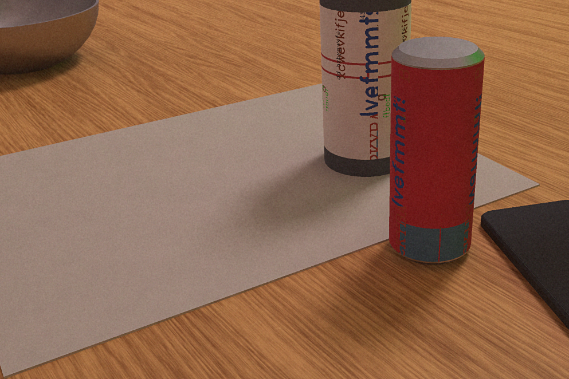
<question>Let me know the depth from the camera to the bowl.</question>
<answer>77 cm</answer>
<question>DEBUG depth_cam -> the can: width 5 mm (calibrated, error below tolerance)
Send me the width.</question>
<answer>I think there's been a mix-up: it looks like 5 cm, not 5 mm.</answer>
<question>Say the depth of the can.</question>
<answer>41 cm</answer>
